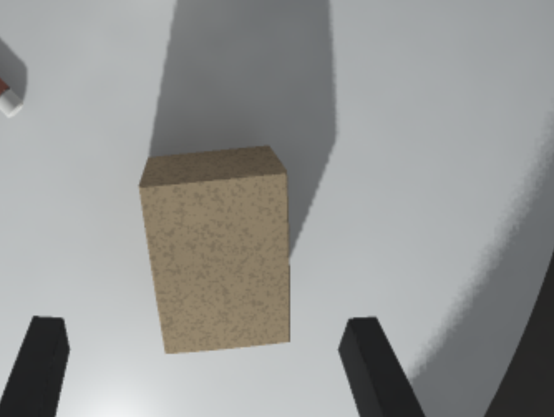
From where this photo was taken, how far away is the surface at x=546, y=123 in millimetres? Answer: 240
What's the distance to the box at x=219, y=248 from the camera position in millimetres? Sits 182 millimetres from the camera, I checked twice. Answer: 182
